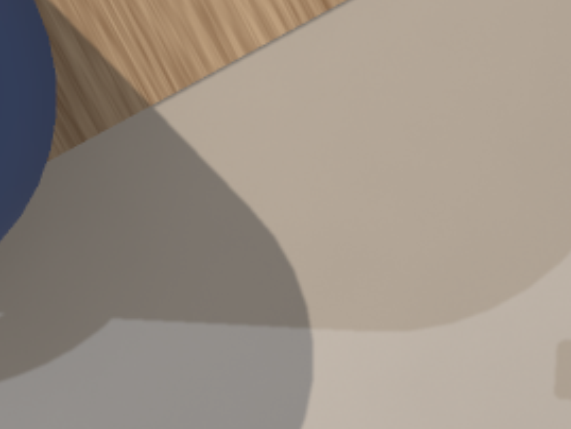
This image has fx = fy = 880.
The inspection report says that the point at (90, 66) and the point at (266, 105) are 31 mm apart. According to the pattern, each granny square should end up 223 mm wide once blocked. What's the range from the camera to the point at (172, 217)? The camera is separated from the point at (172, 217) by 154 mm.
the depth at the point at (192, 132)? The distance between the lens and the point at (192, 132) is 152 mm.
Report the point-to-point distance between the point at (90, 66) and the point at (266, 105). The straight-line distance between the point at (90, 66) and the point at (266, 105) is 31 mm.
